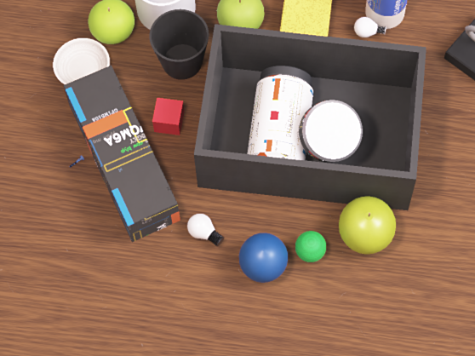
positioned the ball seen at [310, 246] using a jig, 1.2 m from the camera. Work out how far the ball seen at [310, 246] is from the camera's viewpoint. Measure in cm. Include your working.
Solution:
Distance from the camera = 120.0 cm (from the question)
No estimate is needed, so the answer is 120.0 cm.
